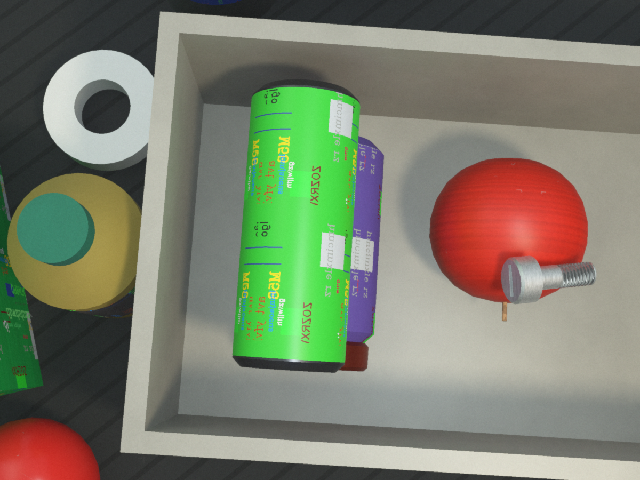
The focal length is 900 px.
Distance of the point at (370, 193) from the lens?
About 47.1 cm
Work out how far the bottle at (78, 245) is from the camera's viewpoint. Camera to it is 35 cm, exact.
35 cm
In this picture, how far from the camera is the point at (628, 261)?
About 48.6 cm
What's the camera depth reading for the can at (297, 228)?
About 37.3 cm
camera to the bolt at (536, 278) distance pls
About 39.3 cm
